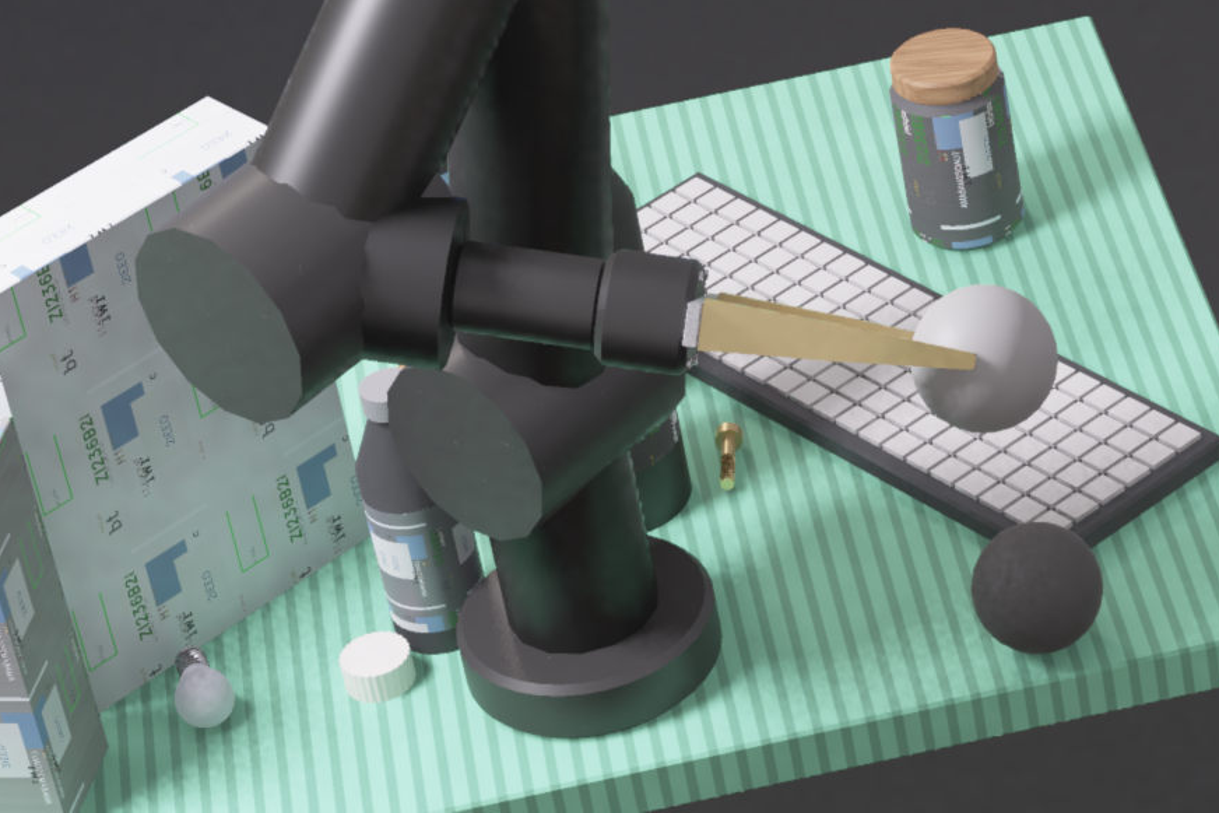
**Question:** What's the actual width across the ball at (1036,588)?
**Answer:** 0.2 feet

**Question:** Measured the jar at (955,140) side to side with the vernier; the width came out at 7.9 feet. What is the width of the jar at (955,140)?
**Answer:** 7.9 feet can't be right. It looks like about 0.2 feet.

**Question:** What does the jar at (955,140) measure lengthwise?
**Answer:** 0.4 feet

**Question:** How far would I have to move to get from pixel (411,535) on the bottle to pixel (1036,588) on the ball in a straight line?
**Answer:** 1.1 feet

